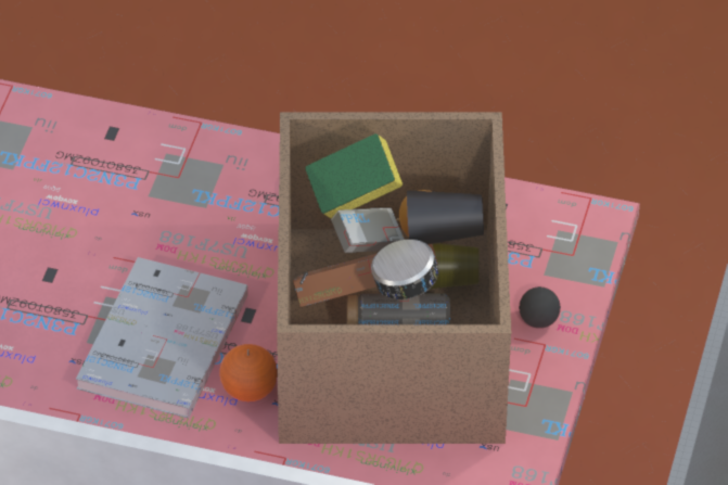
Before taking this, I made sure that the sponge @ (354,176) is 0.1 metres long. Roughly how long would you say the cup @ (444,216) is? 0.09 metres
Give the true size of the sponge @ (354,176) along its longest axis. 0.1 metres
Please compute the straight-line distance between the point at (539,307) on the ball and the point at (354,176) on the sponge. 0.27 metres
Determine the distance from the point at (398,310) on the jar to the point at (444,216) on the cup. 0.14 metres
